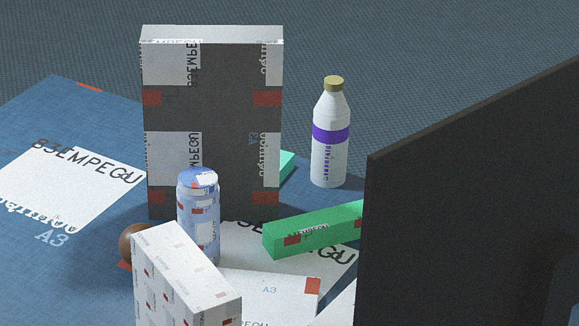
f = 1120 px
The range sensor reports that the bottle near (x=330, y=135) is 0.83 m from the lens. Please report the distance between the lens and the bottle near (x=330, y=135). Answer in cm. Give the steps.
Depth: about 83.0 cm (given)
Answer: 83.0 cm
